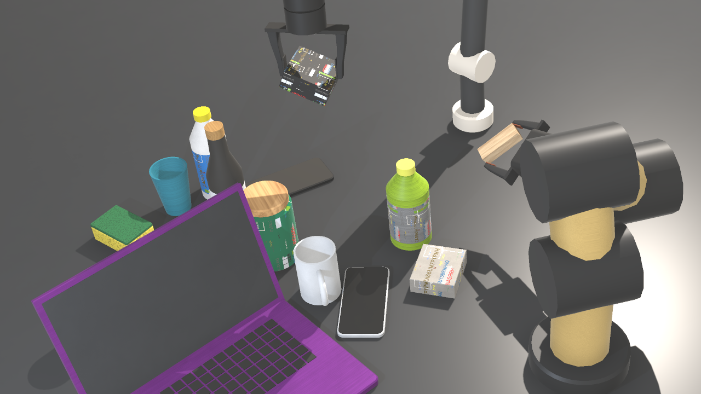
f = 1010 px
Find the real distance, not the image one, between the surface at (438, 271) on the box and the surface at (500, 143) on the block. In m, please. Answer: 0.23 m
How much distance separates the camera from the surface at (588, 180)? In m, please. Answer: 1.23 m
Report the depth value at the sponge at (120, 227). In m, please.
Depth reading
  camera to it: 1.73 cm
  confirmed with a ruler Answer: It looks closer to 1.73 m, so I'd double-check that 1.73 cm.
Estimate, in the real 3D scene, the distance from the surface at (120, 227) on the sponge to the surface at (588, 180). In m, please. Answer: 0.85 m
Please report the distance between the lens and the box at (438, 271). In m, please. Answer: 1.58 m
